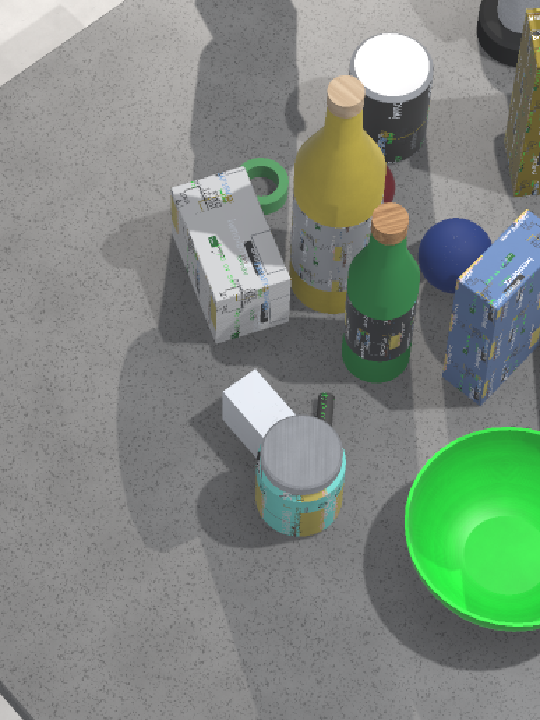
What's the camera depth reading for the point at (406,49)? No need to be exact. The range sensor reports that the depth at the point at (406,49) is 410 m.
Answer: I think there's been a mix-up: it looks like 2.5 m, not 410 m.
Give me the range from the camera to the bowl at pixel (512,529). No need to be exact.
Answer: approximately 2.4 m
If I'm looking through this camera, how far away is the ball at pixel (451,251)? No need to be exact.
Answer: approximately 2.5 m
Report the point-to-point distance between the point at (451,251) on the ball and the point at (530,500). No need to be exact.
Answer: approximately 0.2 m
